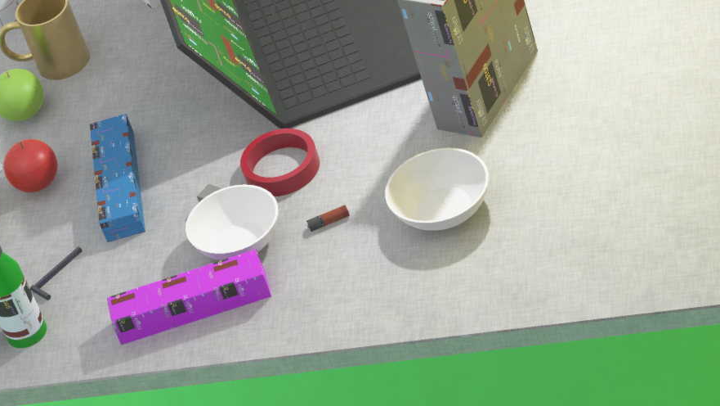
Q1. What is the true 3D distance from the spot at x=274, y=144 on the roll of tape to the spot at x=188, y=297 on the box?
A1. 0.28 m.

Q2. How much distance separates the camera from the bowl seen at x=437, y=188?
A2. 3.22 m.

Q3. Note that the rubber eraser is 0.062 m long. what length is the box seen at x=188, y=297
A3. 0.19 m.

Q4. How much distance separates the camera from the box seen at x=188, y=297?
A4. 3.15 m.

